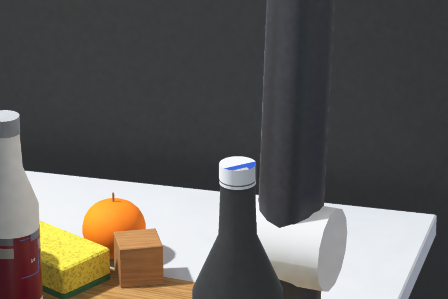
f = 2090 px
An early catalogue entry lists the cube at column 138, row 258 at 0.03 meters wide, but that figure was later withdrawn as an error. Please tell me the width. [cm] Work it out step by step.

Distance ≈ 217.6 cm
Edges: (114, 260), (163, 256)
Size in pixels = √((163 − 114)² + (260 − 256)²) = 49 px
Actual size = distance × size in pixels ÷ focal length = 217.6 × 49 ÷ 2090 = 5.1 cm
